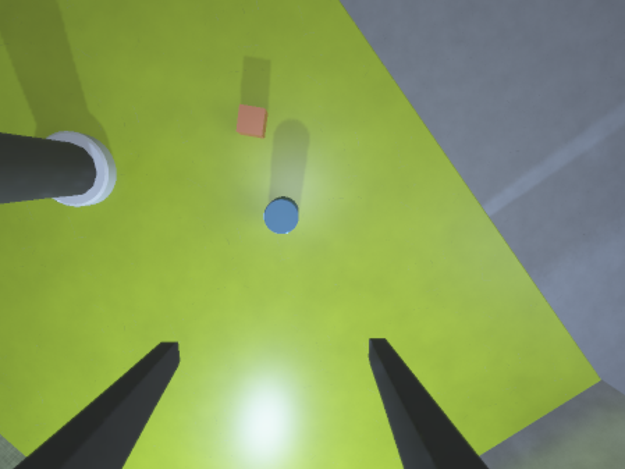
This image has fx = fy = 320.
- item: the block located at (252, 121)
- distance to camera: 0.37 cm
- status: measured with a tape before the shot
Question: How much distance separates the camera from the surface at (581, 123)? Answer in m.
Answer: 1.151 m

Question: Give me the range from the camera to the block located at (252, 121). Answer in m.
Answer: 0.37 cm can't be right. It looks like about 0.367 m.

